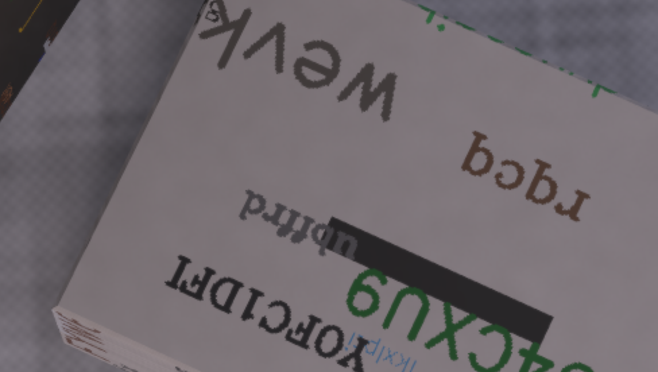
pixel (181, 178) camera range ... 26 inches.
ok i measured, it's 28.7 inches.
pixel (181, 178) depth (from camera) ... 28.7 inches.
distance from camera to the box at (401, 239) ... 28.6 inches.
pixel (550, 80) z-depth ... 28.8 inches.
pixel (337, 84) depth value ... 28.8 inches.
